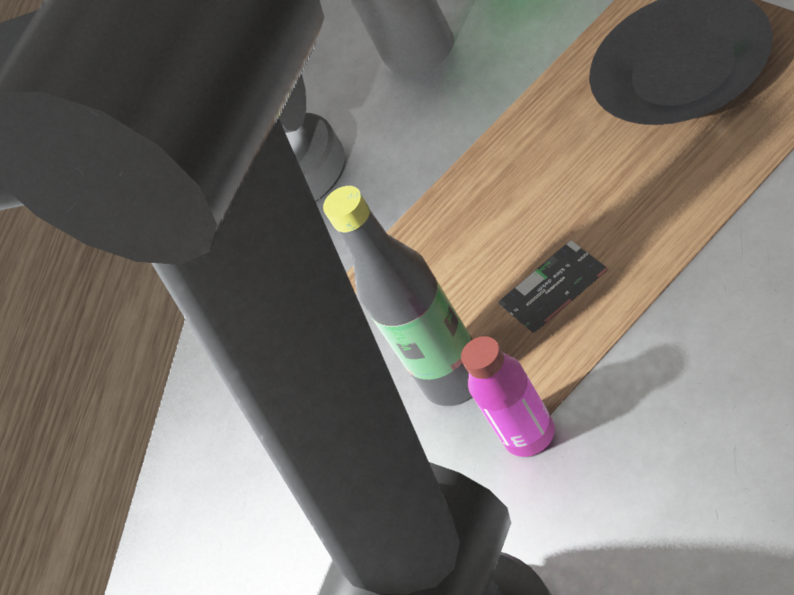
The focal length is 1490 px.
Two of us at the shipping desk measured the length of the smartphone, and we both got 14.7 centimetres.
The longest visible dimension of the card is 8.5 centimetres.
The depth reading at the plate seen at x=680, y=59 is 138.3 centimetres.
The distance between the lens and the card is 128.3 centimetres.
